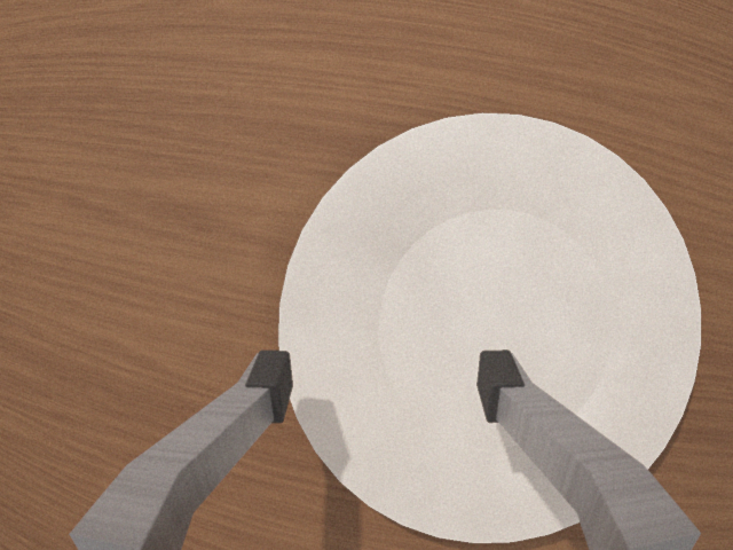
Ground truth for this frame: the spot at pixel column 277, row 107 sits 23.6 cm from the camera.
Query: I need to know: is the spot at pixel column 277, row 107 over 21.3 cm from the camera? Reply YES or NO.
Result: YES
